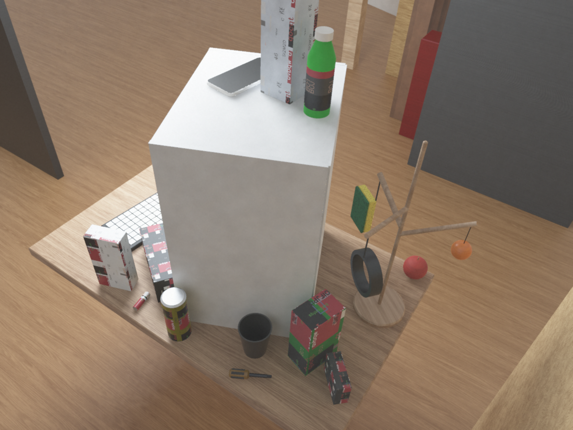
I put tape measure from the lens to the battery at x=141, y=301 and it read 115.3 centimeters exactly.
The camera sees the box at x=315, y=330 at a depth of 94 centimeters.
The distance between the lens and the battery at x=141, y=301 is 115.3 centimeters.
